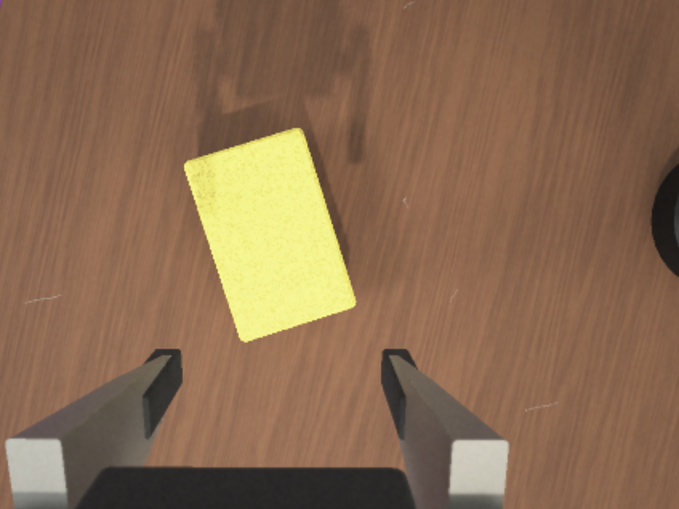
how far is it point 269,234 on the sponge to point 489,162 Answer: 14.6 cm.
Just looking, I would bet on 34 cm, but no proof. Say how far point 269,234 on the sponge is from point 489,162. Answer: 14.6 cm.
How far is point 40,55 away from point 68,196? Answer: 8.3 cm.
